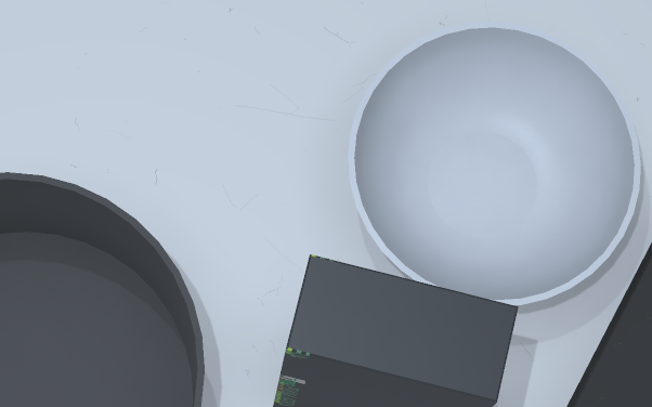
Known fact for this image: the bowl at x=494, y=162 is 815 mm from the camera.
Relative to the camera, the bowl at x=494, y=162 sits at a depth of 815 mm.
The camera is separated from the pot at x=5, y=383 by 783 mm.
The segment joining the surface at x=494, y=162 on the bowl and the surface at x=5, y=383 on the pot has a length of 214 mm.
